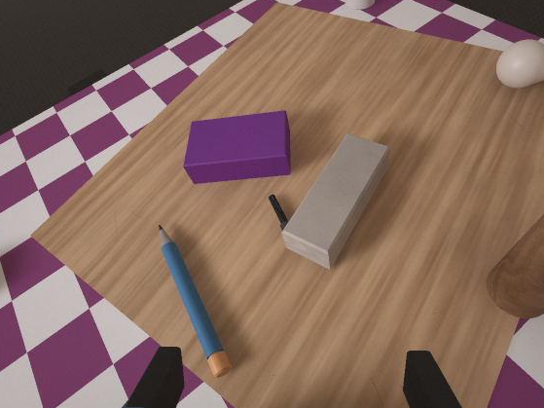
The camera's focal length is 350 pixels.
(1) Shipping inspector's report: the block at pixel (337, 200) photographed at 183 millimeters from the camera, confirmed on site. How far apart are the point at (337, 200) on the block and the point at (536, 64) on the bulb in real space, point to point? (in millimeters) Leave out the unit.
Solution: 152
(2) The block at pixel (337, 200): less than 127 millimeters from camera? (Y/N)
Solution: N
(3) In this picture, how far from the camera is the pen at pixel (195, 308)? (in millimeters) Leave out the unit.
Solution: 179
